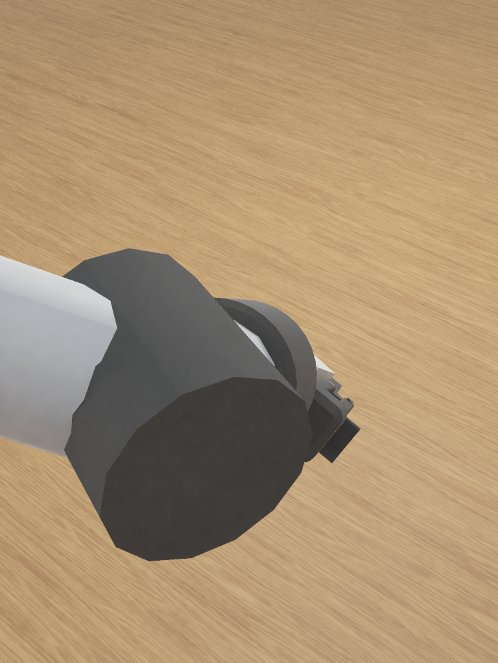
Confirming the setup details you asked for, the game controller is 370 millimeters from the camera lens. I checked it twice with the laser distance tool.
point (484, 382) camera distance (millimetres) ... 2129
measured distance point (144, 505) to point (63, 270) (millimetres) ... 2250
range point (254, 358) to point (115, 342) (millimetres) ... 45
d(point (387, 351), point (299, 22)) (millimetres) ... 2352
